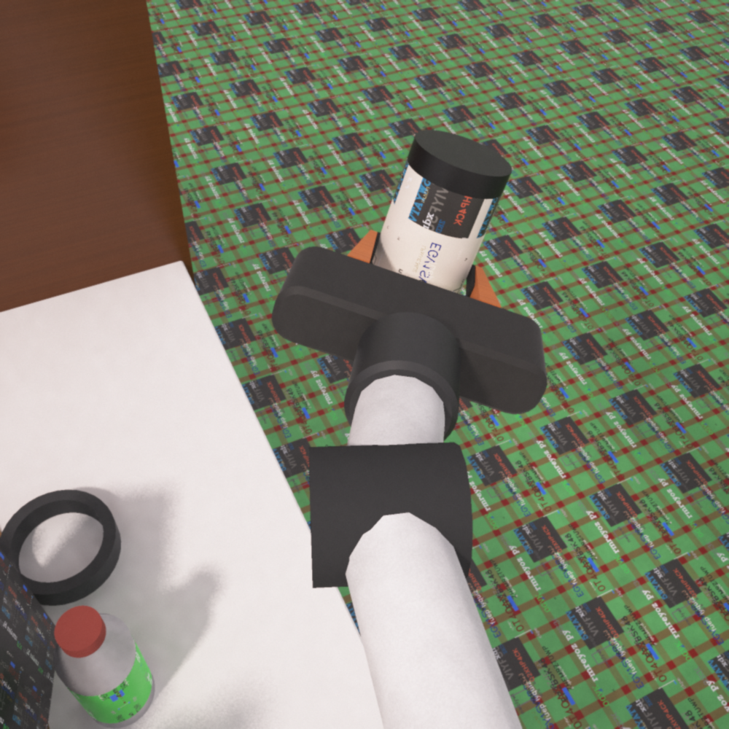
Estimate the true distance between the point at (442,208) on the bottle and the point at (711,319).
~185.9cm
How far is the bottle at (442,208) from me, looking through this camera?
~48.5cm
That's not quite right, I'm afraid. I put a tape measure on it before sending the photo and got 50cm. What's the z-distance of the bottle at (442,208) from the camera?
50cm
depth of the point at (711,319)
~219.4cm
